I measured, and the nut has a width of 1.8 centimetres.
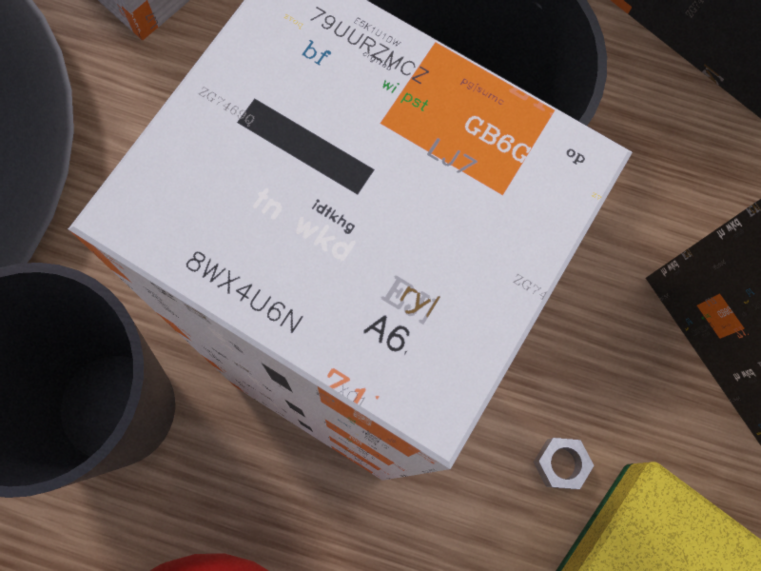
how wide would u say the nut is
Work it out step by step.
Physical size = 1.8 cm (as stated)
Answer: 1.8 cm
